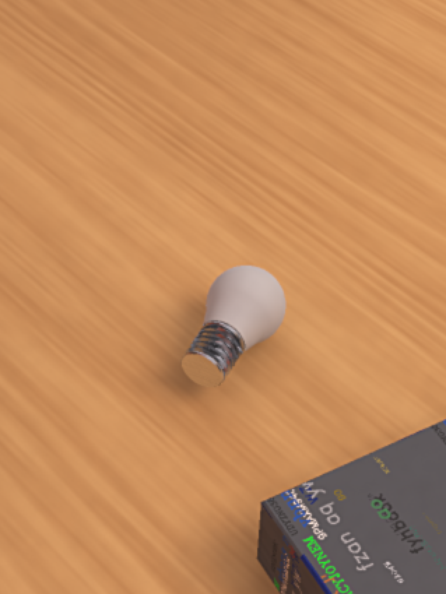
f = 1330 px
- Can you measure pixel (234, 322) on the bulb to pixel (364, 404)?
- A string stretched from pixel (234, 322) on the bulb to pixel (364, 404) would measure 5.4 cm.
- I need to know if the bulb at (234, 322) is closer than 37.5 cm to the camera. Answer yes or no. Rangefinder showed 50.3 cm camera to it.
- no
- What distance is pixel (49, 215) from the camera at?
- The range from the camera to pixel (49, 215) is 57.9 cm.
